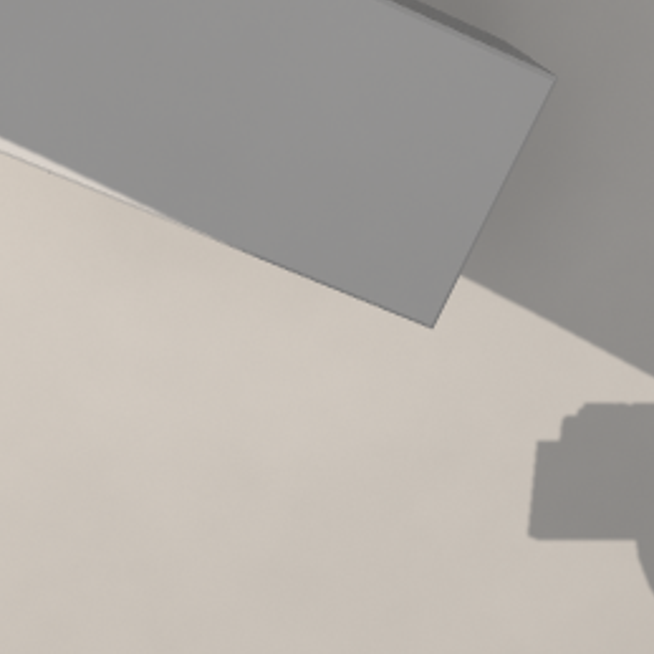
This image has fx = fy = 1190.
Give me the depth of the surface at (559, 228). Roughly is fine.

10 inches

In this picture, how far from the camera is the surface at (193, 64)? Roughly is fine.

8 inches

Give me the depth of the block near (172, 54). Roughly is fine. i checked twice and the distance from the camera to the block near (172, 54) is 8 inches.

8 inches

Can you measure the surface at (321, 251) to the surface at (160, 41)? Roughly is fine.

2 inches

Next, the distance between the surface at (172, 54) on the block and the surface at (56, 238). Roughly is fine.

3 inches

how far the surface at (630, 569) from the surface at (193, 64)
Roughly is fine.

7 inches

